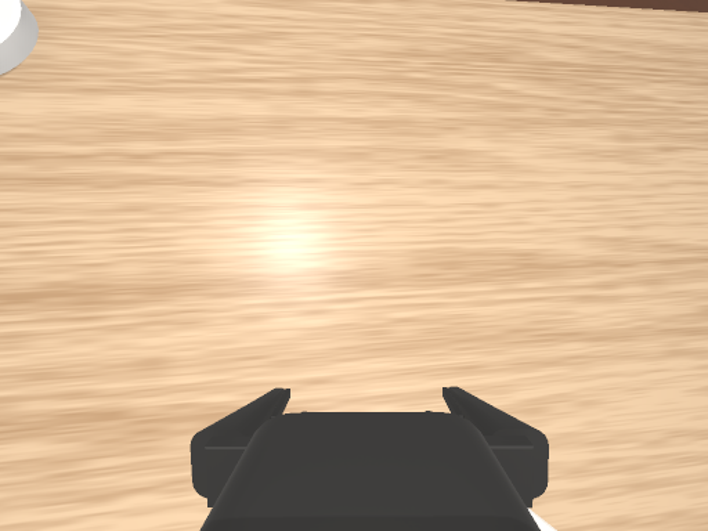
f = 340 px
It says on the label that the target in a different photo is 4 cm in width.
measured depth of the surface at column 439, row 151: 28.2 cm.
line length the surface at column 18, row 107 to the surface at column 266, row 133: 17.9 cm.
